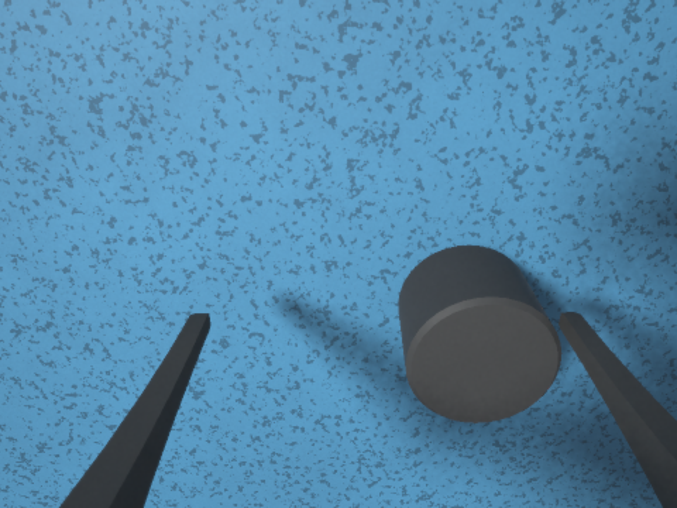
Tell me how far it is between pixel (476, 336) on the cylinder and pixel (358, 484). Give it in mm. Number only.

102

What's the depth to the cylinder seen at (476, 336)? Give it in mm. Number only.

134

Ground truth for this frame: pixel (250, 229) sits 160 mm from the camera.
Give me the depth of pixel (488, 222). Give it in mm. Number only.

156

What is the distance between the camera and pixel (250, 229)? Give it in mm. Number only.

160

